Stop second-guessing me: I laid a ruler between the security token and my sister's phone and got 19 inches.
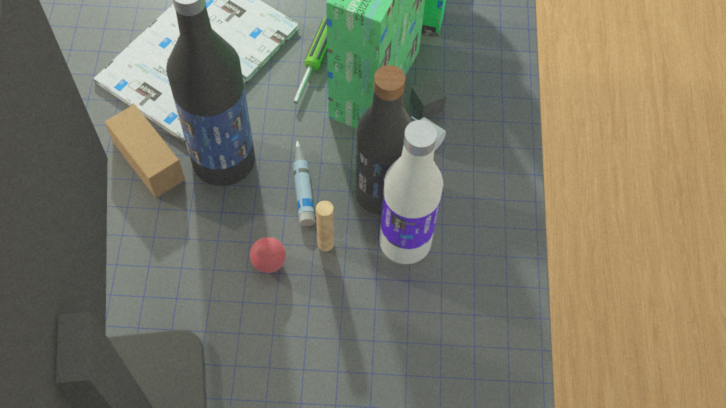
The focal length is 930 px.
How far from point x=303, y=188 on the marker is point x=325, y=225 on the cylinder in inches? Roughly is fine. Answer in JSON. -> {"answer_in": 4}
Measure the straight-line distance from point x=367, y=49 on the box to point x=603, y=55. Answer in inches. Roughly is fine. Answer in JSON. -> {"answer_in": 49}
